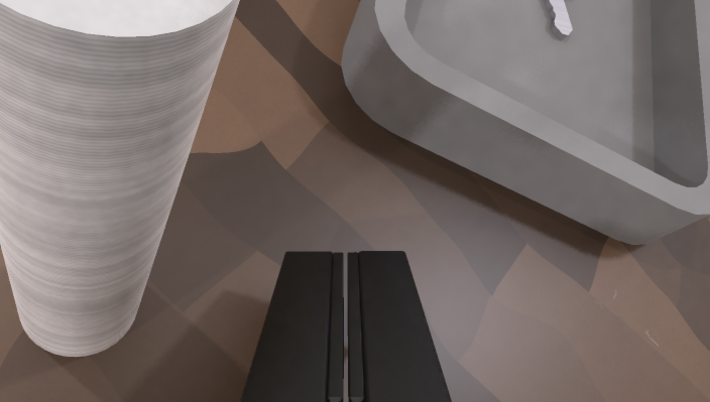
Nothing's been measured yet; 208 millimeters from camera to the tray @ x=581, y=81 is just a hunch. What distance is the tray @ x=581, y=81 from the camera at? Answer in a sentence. The depth of the tray @ x=581, y=81 is 194 millimeters.
